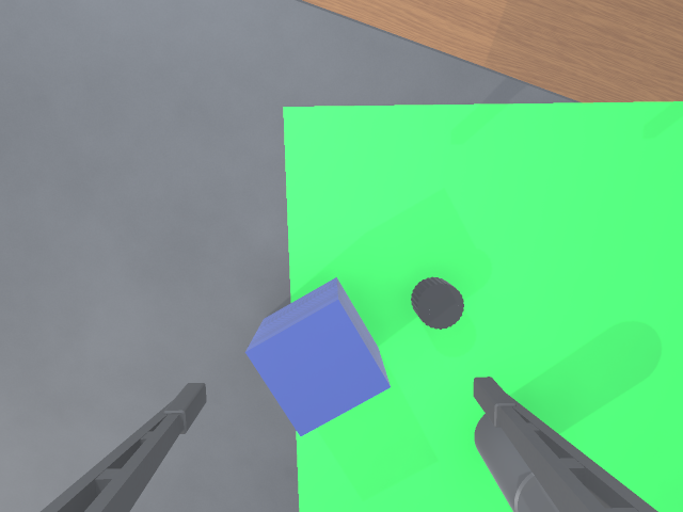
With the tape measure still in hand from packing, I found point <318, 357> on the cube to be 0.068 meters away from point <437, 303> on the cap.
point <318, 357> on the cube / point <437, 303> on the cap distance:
0.068 meters
